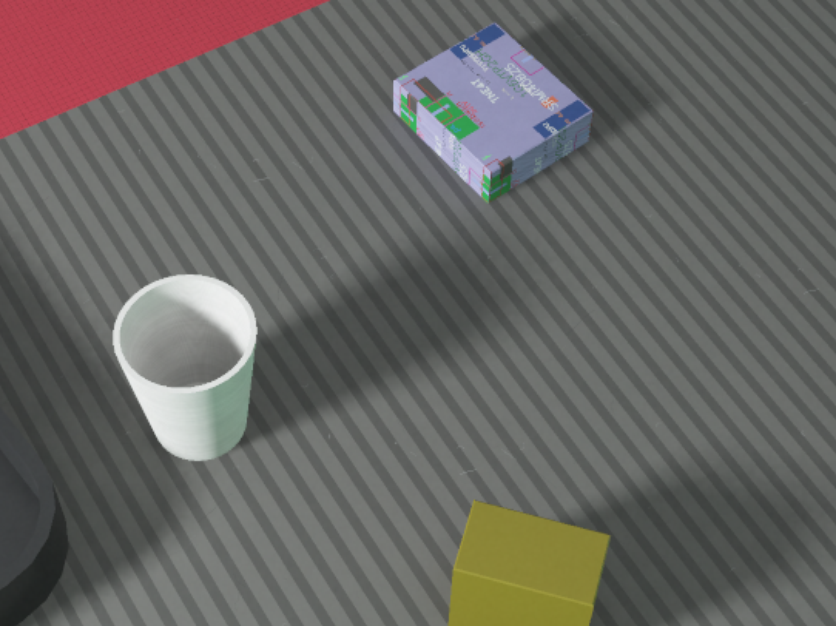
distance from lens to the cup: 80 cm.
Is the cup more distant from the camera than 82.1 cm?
no
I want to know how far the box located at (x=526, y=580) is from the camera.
69.6 cm from the camera.
